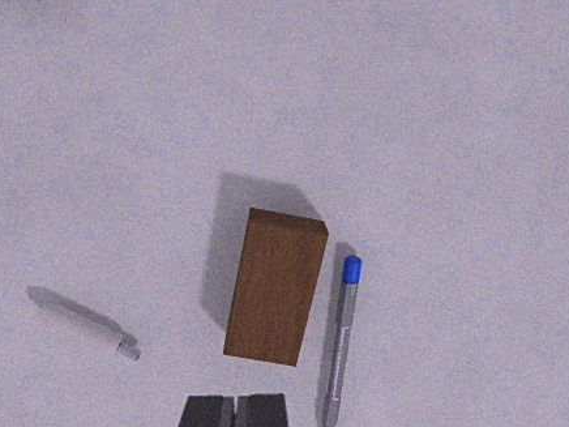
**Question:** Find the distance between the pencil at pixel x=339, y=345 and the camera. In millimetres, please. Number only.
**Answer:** 216

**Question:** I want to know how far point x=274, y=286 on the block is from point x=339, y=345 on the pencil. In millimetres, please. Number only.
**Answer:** 48

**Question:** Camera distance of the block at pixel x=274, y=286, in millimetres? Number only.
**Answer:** 194

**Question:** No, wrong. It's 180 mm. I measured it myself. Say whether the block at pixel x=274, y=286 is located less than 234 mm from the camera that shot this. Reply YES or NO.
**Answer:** YES.

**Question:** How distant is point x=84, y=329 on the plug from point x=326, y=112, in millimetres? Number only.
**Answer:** 134

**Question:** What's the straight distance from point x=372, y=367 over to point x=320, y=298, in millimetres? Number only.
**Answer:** 43

